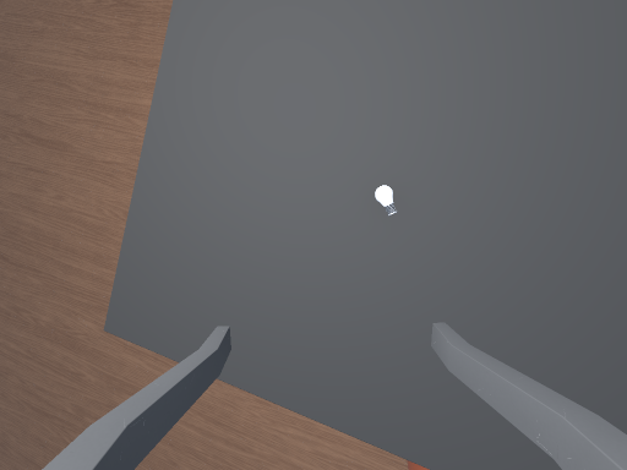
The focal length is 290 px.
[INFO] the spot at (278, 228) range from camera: 38.8 cm
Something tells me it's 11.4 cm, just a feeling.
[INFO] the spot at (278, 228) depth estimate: 38.8 cm
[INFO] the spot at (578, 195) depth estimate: 31 cm
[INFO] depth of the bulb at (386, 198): 33.7 cm
